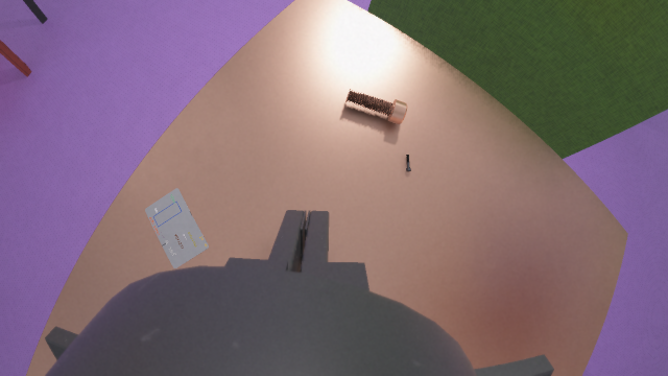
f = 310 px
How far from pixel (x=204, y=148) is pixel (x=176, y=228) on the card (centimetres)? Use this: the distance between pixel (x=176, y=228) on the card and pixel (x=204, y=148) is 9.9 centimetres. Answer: 9.9 centimetres
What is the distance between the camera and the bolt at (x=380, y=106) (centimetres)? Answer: 36.9 centimetres
